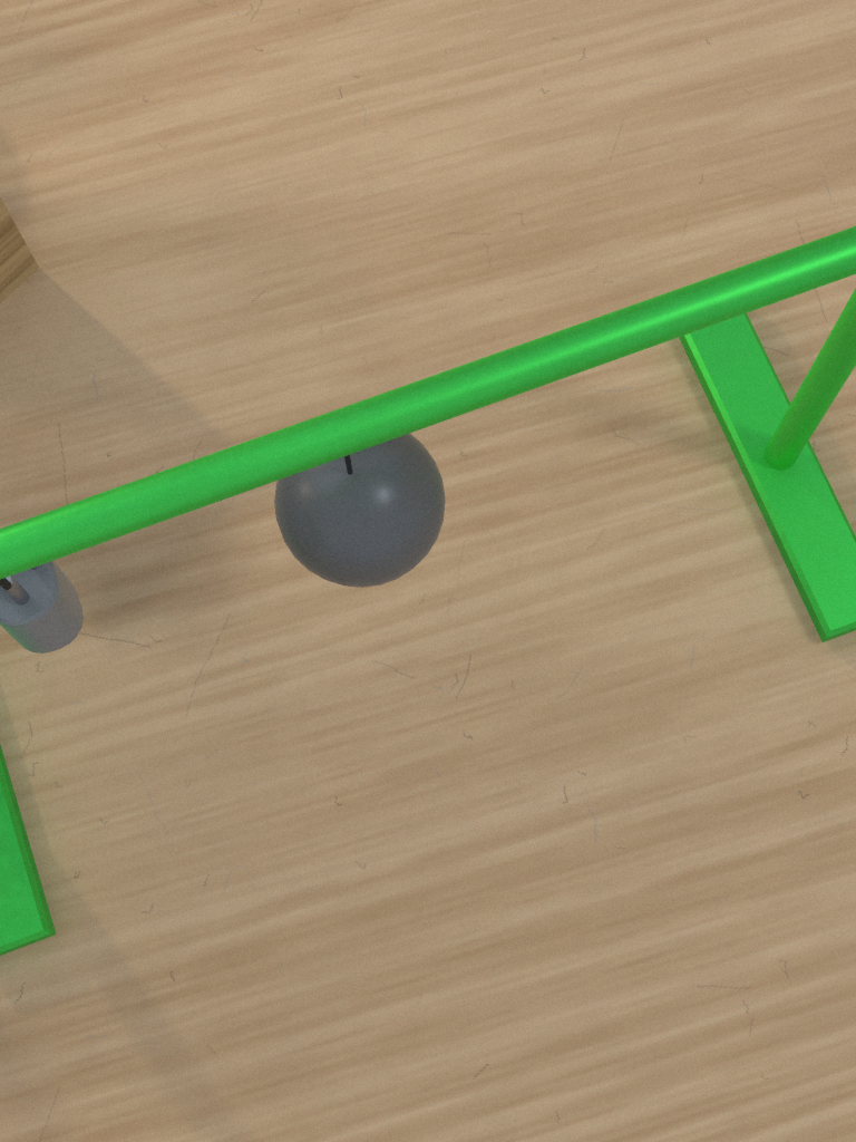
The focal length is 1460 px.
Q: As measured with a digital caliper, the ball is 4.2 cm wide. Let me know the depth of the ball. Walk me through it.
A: Actual size = 4.2 cm (from the question)
Endpoints: (288, 547), (444, 491)
Size in pixels = √((444 − 288)² + (547 − 491)²) = 166 px
Distance = focal length × actual size / size in pixels = 1460 × 4.2 / 166 = 36.9 cm
